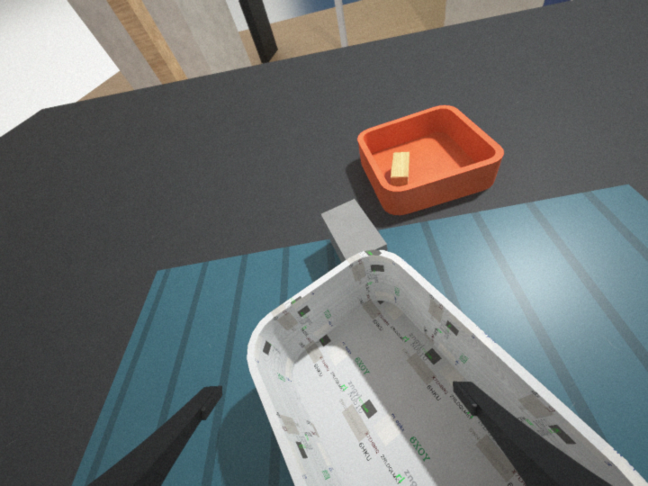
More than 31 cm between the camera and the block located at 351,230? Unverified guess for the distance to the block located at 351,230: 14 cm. No
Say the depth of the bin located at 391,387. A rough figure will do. It's roughly 19 cm from the lens.
